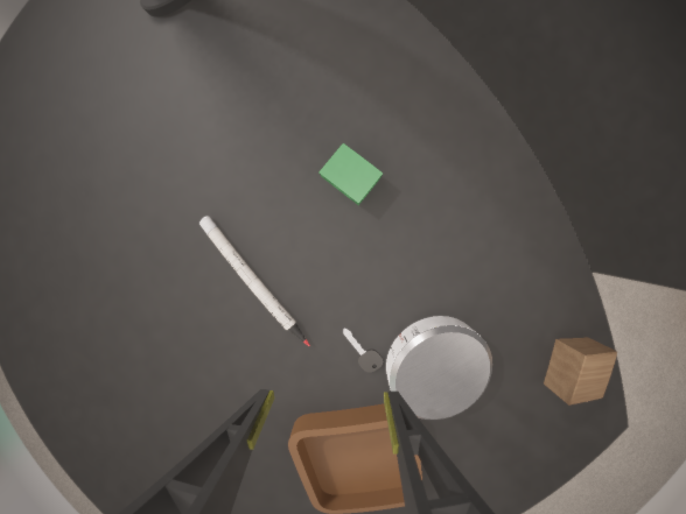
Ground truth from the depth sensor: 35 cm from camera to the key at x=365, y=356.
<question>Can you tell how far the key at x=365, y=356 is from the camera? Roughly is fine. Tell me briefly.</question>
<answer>The camera sees the key at x=365, y=356 at a depth of 35 cm.</answer>
